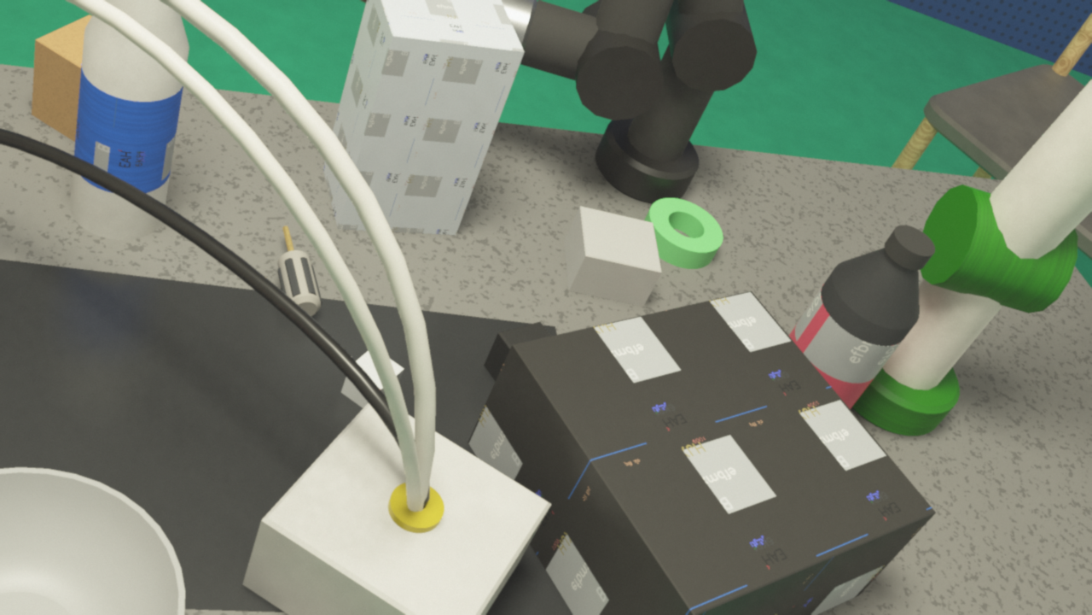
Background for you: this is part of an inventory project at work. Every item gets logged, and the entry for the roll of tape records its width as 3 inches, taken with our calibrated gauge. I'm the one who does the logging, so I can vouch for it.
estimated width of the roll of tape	3 inches
